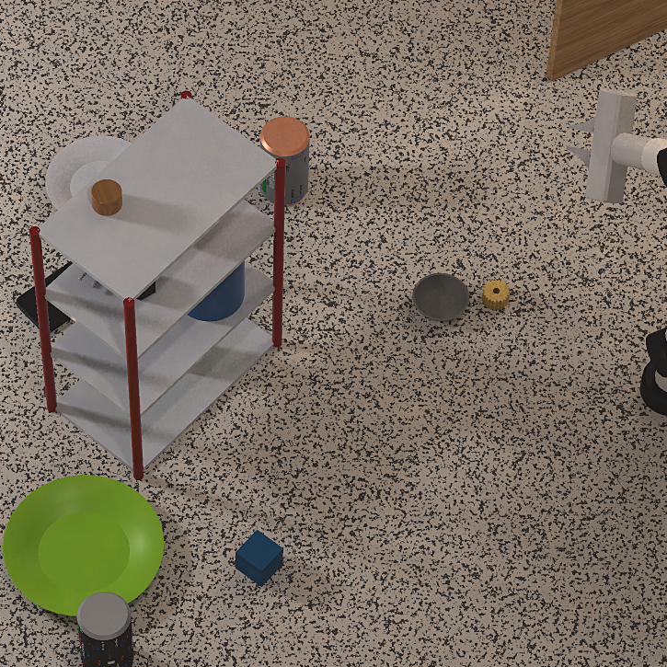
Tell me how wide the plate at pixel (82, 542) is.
I'd estimate 0.2 meters.
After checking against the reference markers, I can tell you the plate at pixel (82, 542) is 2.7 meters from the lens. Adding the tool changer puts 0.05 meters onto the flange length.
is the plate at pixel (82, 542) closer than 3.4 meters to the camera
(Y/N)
Y
